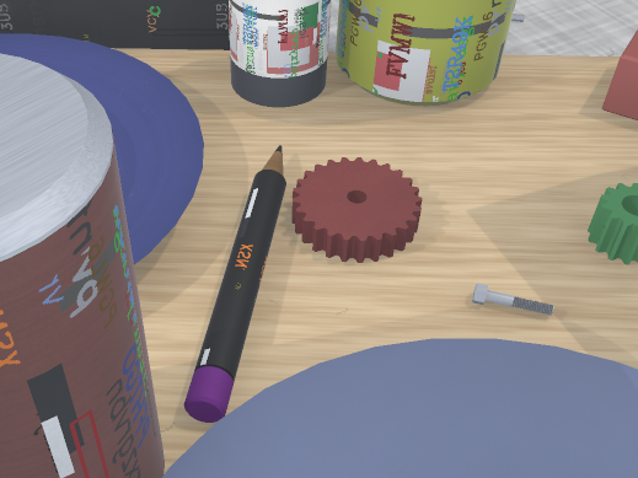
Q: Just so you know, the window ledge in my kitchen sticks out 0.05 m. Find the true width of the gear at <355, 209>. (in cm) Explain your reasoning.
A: Distance from the camera ≈ 30.4 cm
Edges: (293, 206), (420, 213)
Size in pixels = √((420 − 293)² + (213 − 206)²) = 127 px
Focal length ≈ 820 px
True size = distance from the camera × size in pixels / focal length = 30.4 × 127 / 820 = 4.7 cm
